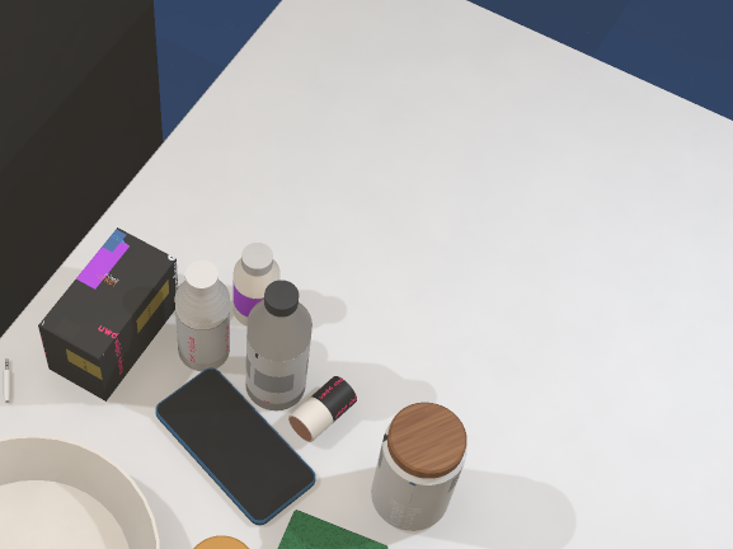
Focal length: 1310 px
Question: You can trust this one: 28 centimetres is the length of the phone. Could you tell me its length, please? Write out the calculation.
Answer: Actual span = 28.0 cm (your figure)
So the length is 28.0 cm.
